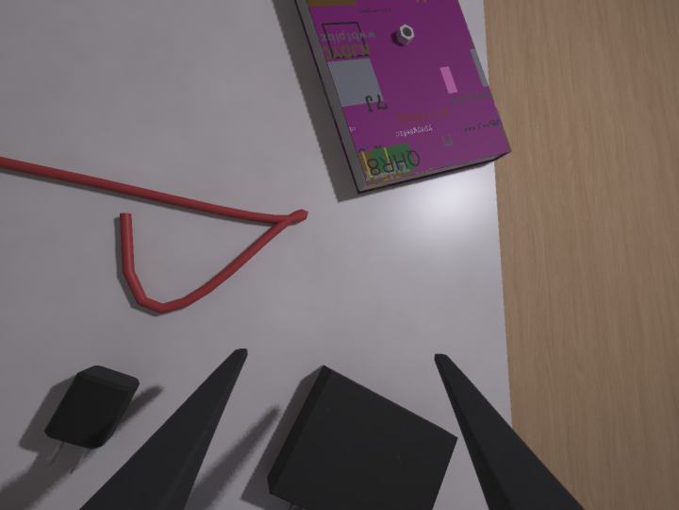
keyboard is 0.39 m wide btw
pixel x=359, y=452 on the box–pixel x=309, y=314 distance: 0.101 m.
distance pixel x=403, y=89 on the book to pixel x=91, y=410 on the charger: 0.314 m.
